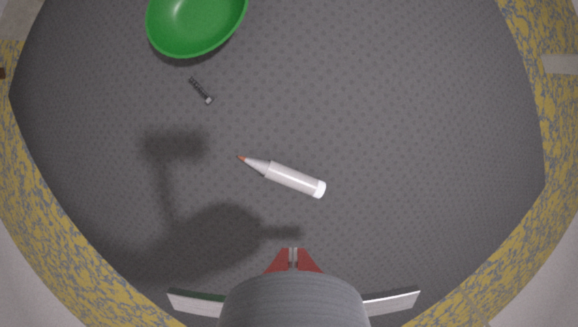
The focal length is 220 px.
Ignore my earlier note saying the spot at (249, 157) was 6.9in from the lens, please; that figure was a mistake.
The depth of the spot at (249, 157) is 9in.
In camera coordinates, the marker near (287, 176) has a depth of 8.5in.
